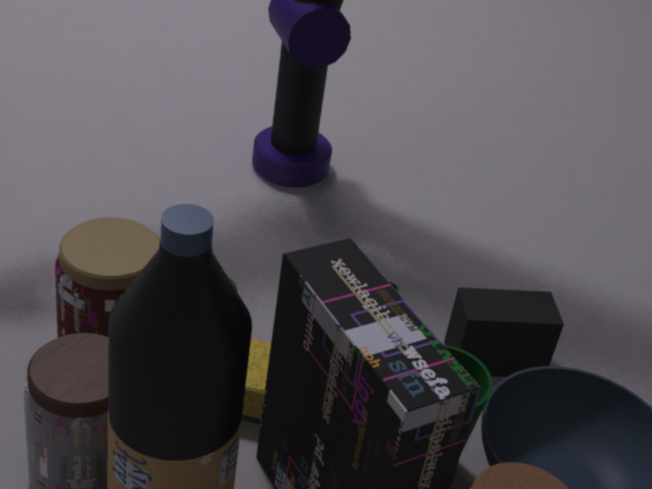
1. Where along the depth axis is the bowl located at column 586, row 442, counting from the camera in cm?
90.3
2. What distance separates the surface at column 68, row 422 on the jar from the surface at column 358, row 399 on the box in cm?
21.3
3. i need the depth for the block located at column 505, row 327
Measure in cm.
93.4
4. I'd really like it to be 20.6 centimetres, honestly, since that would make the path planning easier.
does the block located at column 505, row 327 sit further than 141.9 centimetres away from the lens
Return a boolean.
False
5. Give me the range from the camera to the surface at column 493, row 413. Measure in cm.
87.4
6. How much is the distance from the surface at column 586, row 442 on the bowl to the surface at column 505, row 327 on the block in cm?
12.2
